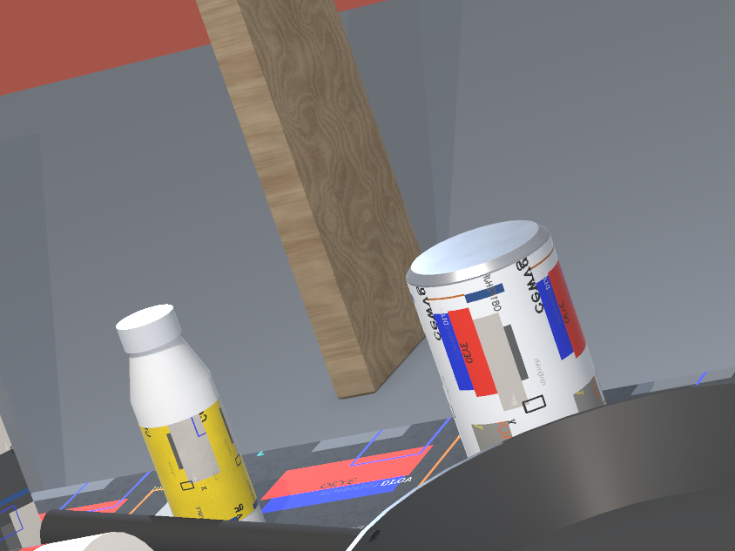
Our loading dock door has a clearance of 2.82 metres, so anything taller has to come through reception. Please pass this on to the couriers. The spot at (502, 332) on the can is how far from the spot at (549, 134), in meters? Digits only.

3.36

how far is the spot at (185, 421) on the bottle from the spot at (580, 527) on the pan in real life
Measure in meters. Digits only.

0.22

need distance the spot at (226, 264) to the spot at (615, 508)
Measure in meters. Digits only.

3.33

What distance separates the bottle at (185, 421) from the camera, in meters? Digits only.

1.55

